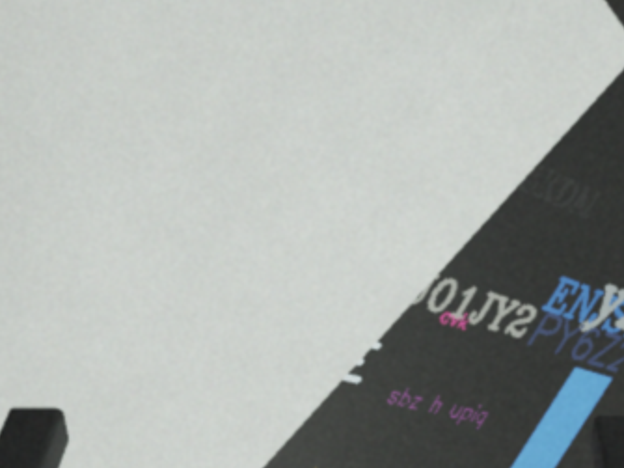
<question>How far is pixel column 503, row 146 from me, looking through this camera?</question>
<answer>31.2 cm</answer>
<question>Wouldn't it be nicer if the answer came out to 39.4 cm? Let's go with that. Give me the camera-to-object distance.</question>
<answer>31.2 cm</answer>
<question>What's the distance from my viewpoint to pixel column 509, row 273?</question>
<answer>39.3 cm</answer>
